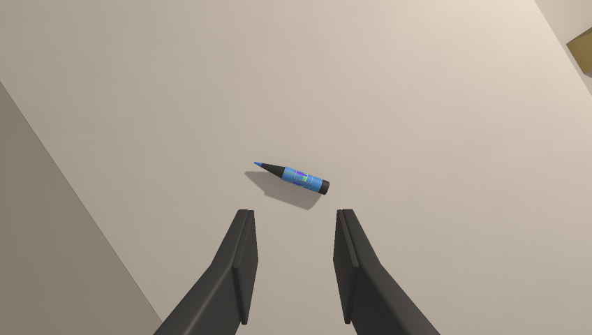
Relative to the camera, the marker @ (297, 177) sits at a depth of 301mm.
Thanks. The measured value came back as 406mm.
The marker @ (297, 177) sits 406mm from the camera.
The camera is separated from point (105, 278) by 1613mm.
